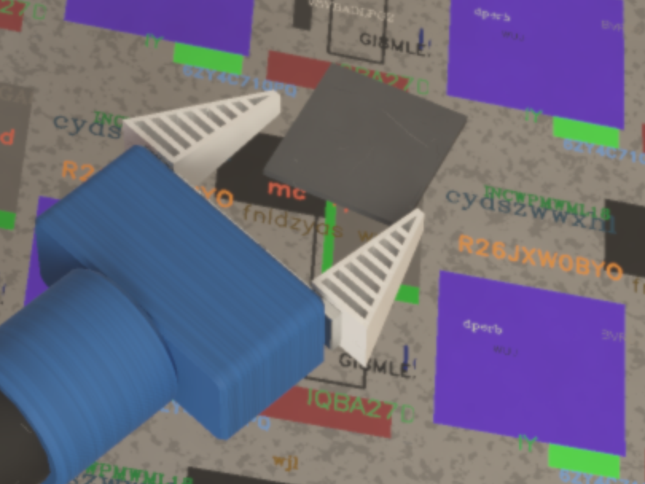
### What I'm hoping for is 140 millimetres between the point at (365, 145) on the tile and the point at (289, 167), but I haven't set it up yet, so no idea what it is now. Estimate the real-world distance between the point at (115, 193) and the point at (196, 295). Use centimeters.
6.1

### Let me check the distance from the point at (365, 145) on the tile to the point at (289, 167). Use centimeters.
3.4

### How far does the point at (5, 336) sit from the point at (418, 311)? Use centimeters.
30.4

